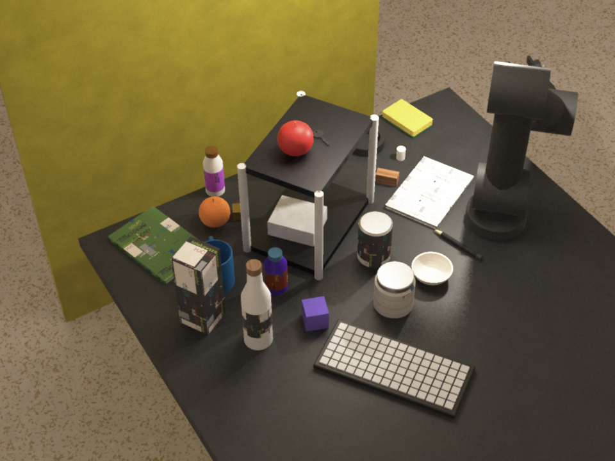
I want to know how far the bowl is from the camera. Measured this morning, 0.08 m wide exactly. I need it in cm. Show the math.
True size ~ 8.0 cm (as stated)
Edge pixels: (412, 268), (452, 268)
Size in pixels = 452 - 412 = 40 px
Focal length ~ 1050 px
Depth = focal length * true size / size in pixels = 1050 * 8.0 / 40 = 210.0 cm
